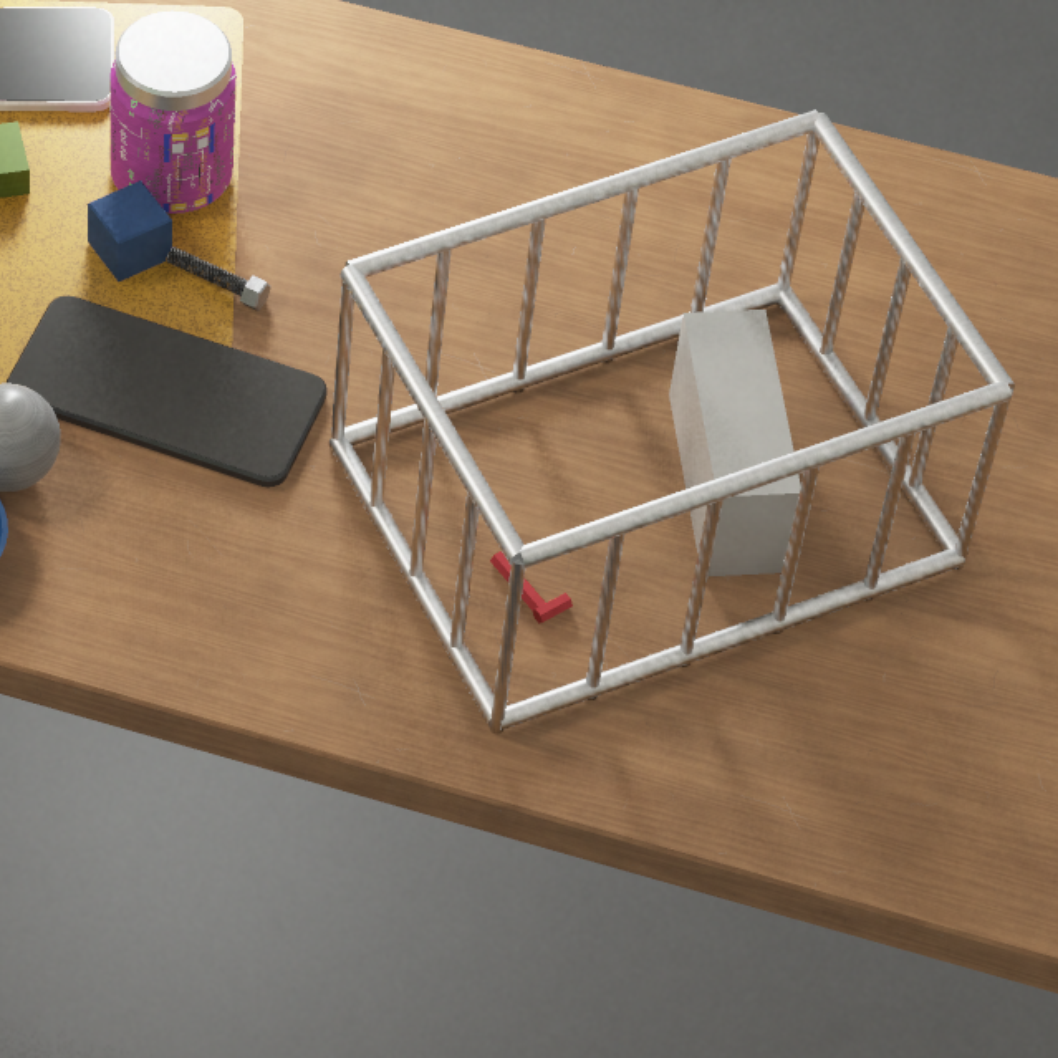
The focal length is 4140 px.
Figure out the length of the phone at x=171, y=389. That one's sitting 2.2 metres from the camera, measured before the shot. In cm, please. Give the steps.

Depth ≈ 220.0 cm, as given
Endpoints: (27, 344), (307, 436)
Apparent size = √((307 − 27)² + (436 − 344)²) = 295 px
Real size = depth × apparent size / focal length = 220.0 × 295 / 4140 = 15.7 cm
